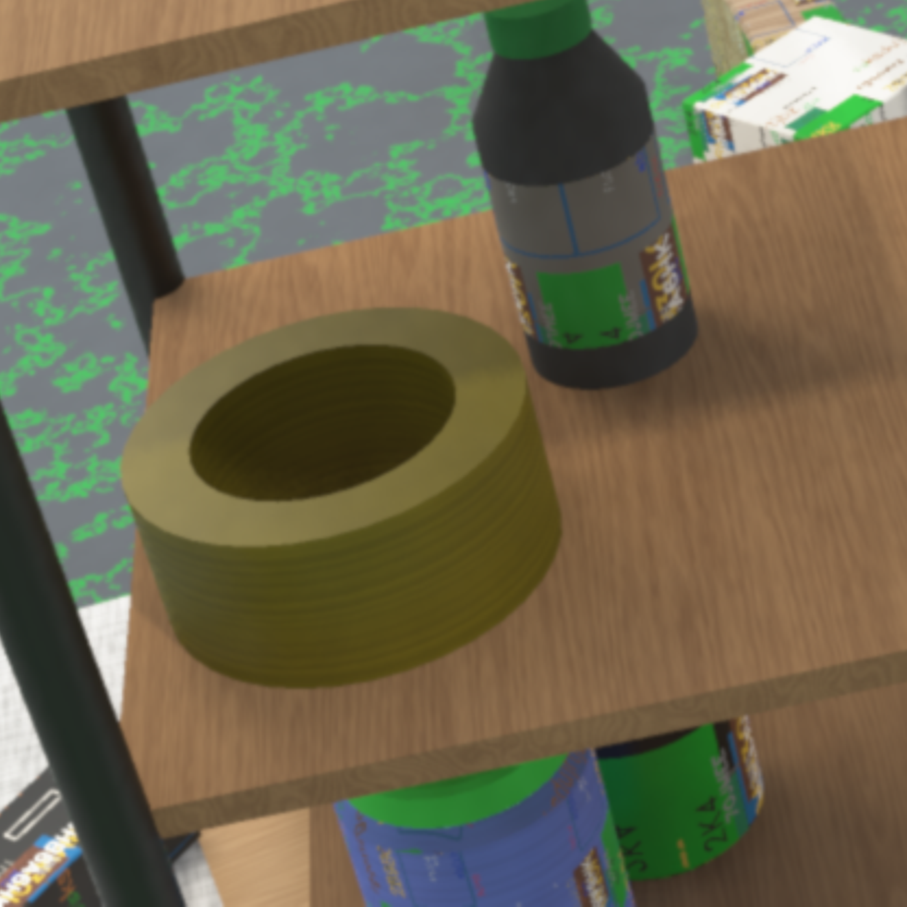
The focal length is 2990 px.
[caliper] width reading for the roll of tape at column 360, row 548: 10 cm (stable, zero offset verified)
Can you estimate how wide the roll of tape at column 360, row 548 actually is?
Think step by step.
Real size ≈ 10.0 cm (as stated)
So the width is 10.0 cm.
